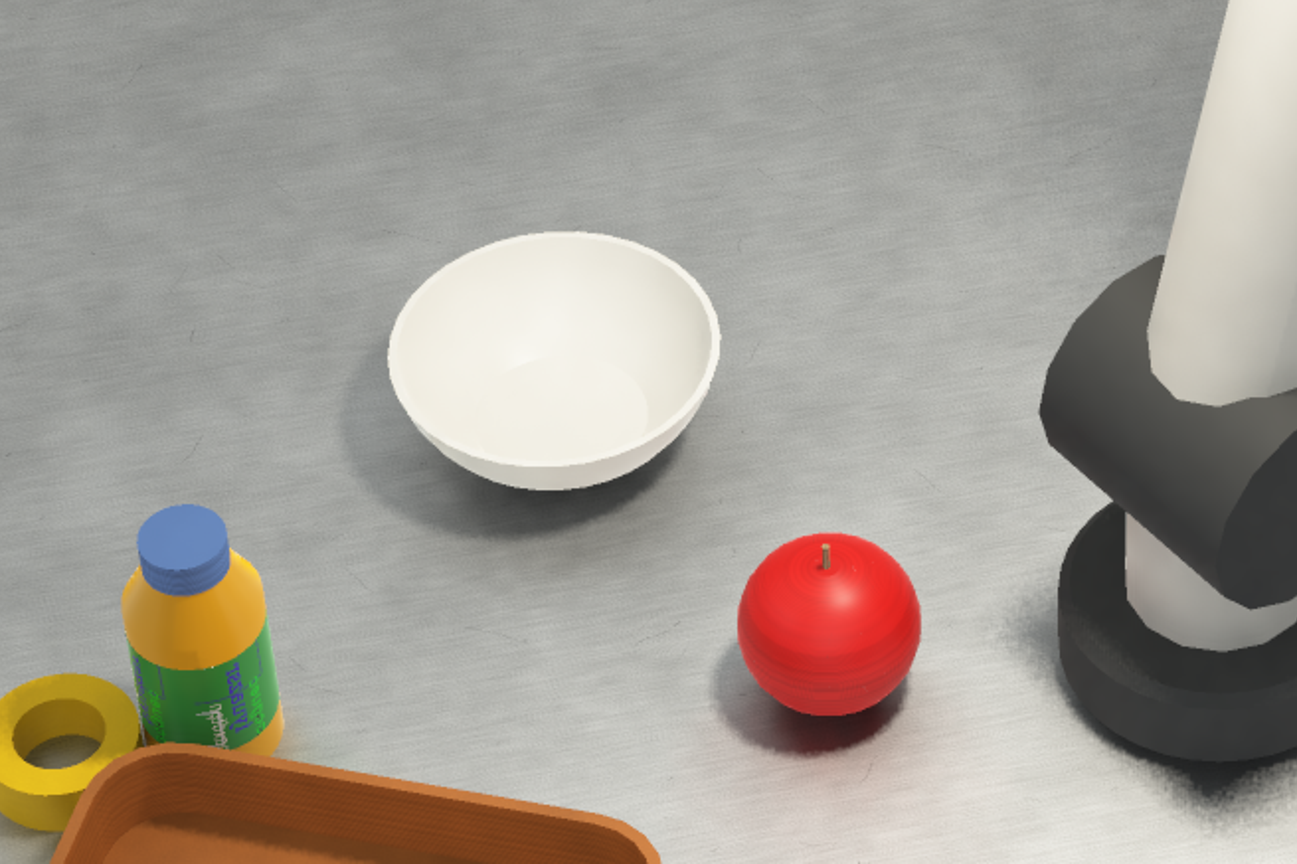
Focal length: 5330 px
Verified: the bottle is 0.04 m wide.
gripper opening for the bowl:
0.1 m
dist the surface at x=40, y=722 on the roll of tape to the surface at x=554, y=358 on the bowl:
0.21 m
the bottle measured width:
0.04 m
